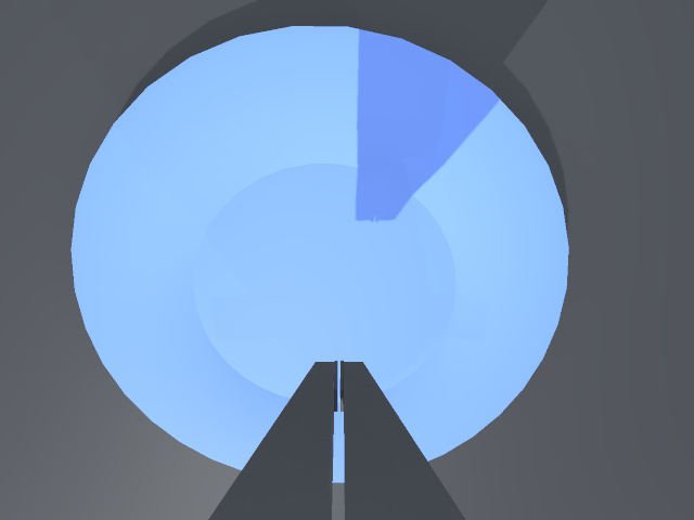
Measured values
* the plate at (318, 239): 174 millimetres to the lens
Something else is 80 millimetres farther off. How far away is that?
254 millimetres.
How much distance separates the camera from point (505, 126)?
About 147 millimetres.
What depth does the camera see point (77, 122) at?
About 157 millimetres.
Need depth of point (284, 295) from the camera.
About 184 millimetres.
